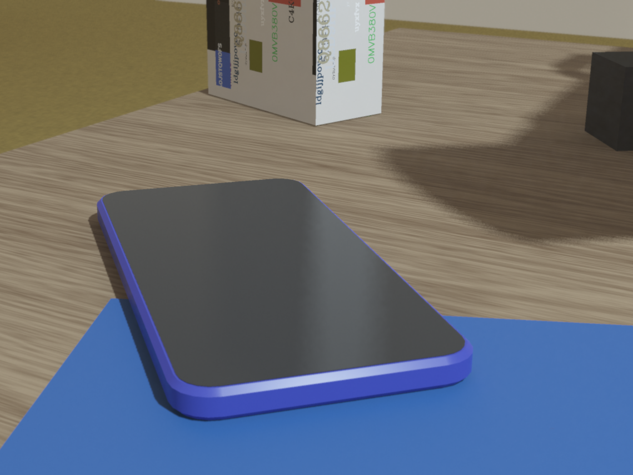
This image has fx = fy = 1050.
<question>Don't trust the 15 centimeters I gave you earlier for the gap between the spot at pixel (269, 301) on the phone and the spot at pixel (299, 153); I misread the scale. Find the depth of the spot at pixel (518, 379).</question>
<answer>The distance between the lens and the spot at pixel (518, 379) is 26 centimeters.</answer>
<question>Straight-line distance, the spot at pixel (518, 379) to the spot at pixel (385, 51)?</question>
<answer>A string stretched from the spot at pixel (518, 379) to the spot at pixel (385, 51) would measure 47 centimeters.</answer>
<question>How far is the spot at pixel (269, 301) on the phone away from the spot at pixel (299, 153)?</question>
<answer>The segment joining the spot at pixel (269, 301) on the phone and the spot at pixel (299, 153) has a length of 18 centimeters.</answer>
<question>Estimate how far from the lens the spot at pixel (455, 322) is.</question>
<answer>The spot at pixel (455, 322) sits 29 centimeters from the camera.</answer>
